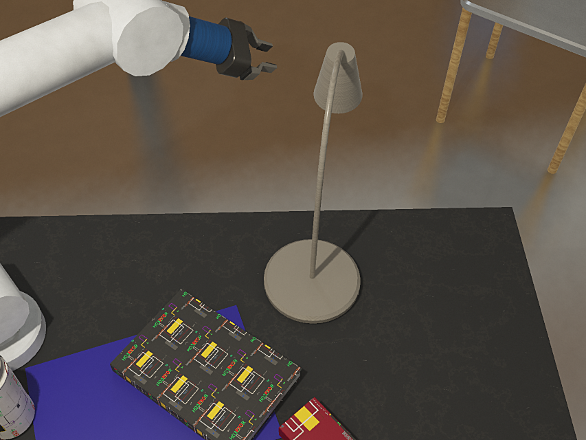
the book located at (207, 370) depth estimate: 1.031 m.
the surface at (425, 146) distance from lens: 2.253 m.
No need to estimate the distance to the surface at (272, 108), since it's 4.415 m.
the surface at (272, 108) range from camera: 4.415 m.
